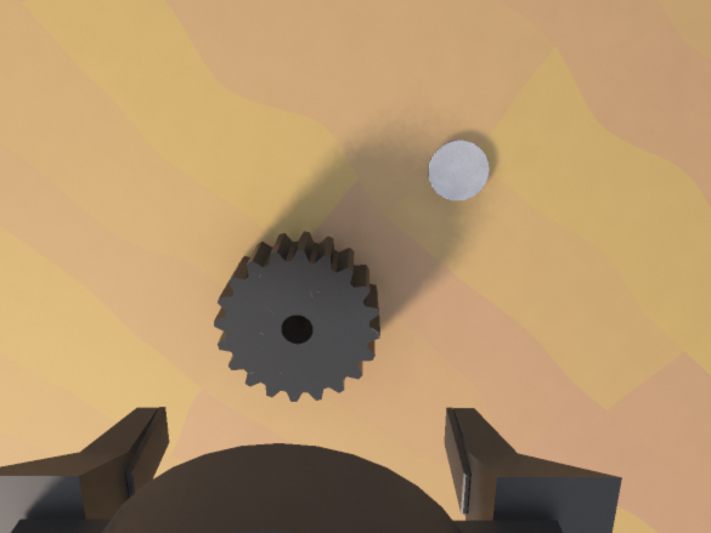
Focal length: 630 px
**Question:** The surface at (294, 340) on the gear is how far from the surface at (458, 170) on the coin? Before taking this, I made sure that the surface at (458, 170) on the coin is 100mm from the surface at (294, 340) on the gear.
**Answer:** 100mm

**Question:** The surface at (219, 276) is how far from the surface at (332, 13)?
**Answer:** ~122mm

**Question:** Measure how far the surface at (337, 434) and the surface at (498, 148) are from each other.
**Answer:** ~157mm

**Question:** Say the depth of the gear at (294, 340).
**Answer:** ~268mm

